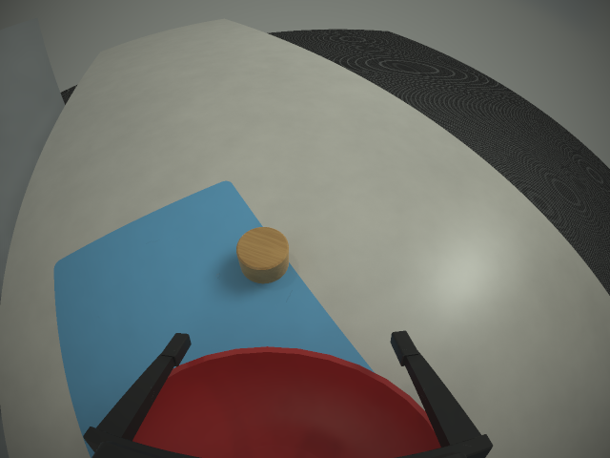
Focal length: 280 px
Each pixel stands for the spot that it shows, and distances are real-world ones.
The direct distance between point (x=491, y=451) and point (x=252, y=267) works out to 9 in.
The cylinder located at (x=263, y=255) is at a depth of 8 in.
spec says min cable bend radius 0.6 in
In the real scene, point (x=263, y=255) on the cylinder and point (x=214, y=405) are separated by 4 in, point to point.
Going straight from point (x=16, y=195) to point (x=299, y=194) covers 35 in.
